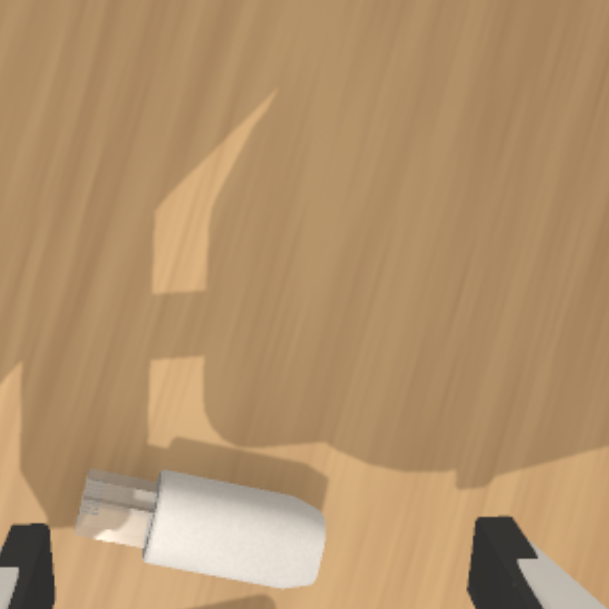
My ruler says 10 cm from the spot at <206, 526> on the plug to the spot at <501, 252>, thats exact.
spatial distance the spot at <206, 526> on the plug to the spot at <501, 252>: 10 cm
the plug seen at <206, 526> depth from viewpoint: 14.9 cm
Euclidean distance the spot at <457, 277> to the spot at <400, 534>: 6.7 cm
